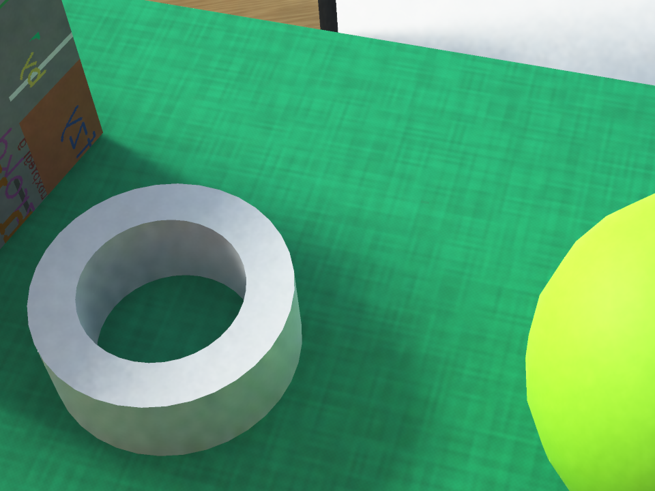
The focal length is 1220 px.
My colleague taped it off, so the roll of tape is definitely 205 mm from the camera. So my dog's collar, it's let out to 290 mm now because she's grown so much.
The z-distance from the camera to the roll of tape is 205 mm.
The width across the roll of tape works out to 41 mm.
